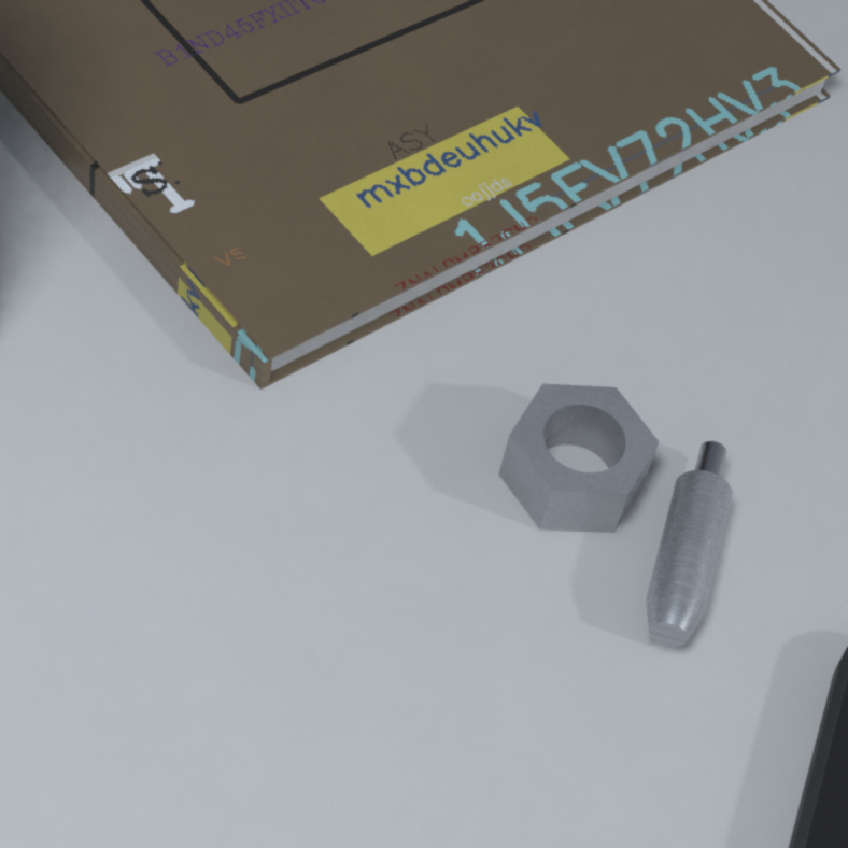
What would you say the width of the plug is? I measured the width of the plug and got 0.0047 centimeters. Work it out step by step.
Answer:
0.0047 centimeters can't be right, so I'll go by the picture.
Depth ~ 42.3 cm
Endpoints: (662, 536), (719, 550)
Span in the image = sqrt((719 - 662)**2 + (550 - 536)**2) = 59 px
Focal length ~ 2210 px
Physical span = depth * span in the image / focal length = 42.3 * 59 / 2210 = 1.1 cm
